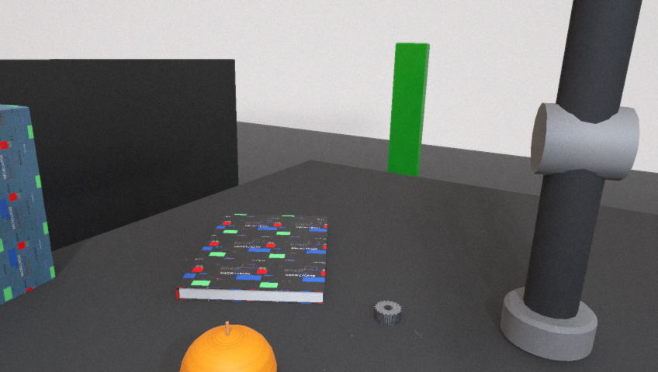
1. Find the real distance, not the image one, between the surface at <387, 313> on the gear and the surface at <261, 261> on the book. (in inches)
The direct distance between the surface at <387, 313> on the gear and the surface at <261, 261> on the book works out to 6.8 inches.
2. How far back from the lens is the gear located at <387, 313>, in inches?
Measured from the camera, the gear located at <387, 313> is 17.8 inches away.
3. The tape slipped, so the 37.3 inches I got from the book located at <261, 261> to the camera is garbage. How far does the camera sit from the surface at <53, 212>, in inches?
The surface at <53, 212> has a depth from the camera of 32.9 inches.
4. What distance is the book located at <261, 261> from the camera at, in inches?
The book located at <261, 261> has a depth from the camera of 21.6 inches.
